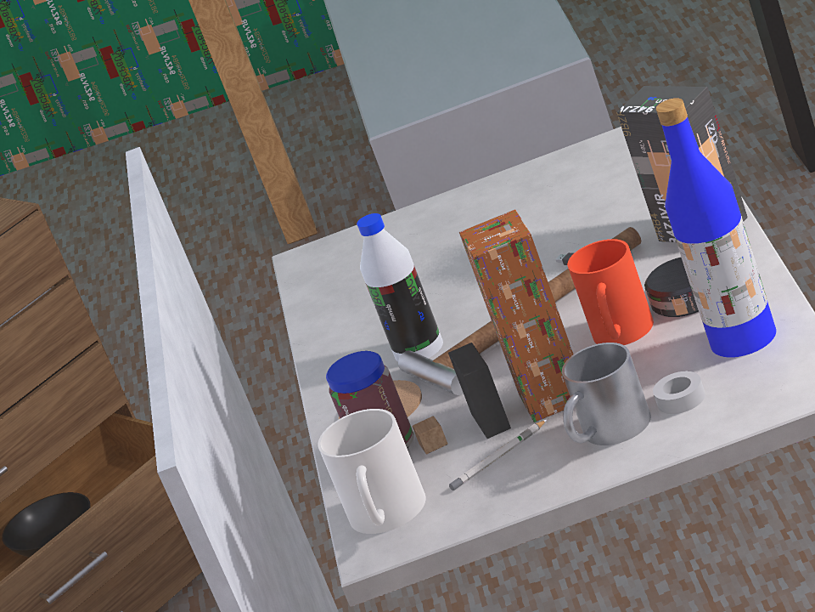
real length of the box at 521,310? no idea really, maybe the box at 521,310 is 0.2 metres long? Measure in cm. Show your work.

Distance ~ 285.7 cm
Edges: (489, 219), (560, 411)
Span in the image = sqrt((560 - 489)**2 + (411 - 219)**2) = 205 px
Focal length ~ 2580 px
True span = distance * span in the image / focal length = 285.7 * 205 / 2580 = 22.7 cm
